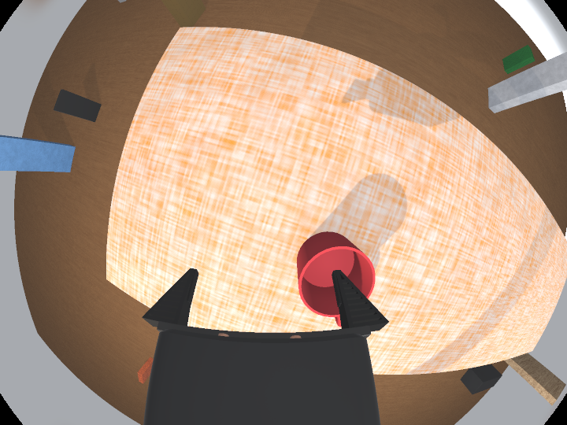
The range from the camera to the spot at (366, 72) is 26cm.
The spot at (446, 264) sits 28cm from the camera.
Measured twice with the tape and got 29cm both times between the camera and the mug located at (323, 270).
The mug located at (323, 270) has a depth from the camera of 29cm.
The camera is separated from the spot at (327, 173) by 28cm.
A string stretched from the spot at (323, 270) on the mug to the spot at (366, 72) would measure 31cm.
